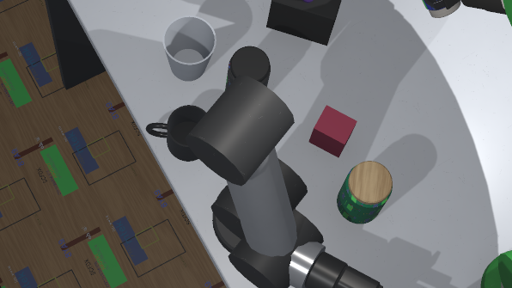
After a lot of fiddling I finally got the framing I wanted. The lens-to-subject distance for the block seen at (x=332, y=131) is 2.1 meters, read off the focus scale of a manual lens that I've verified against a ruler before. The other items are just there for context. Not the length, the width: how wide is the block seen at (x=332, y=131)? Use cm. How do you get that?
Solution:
Depth = 210.0 cm (as stated)
Endpoints: (317, 123), (348, 139)
Size in pixels = √((348 - 317)² + (139 - 123)²) = 35 px
Focal length ≈ 1200 px
Actual size = depth · size in pixels / focal length = 210.0 · 35 / 1200 = 6.1 cm
